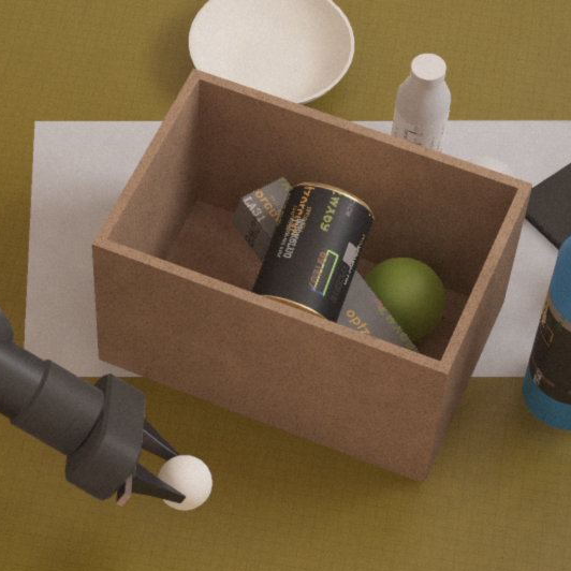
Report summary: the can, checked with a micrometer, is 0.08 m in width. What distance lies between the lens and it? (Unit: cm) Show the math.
Actual span: about 8.0 cm (given)
Opposite edges: (274, 232), (357, 263)
Apparent span = sqrt((357 - 274)^2 + (263 - 232)^2) = 89 px
Focal length: about 2030 px
Depth = focal length * actual span / apparent span = 2030 * 8.0 / 89 = 182.5 cm
